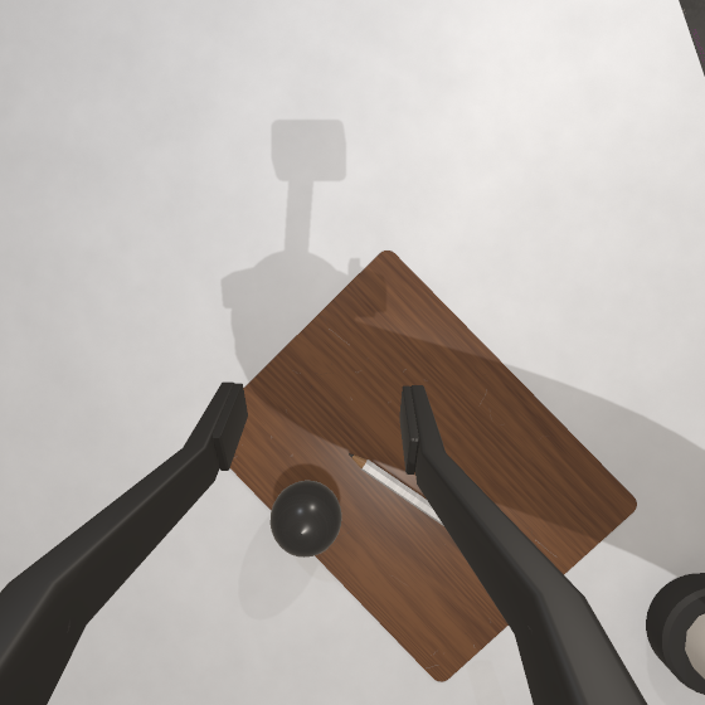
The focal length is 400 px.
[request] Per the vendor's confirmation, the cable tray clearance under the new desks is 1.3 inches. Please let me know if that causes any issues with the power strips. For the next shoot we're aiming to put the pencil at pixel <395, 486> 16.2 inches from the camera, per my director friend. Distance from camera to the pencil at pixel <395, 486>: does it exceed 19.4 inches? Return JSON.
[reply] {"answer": false}
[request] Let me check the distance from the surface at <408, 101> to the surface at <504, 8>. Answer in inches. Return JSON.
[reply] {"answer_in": 4.2}
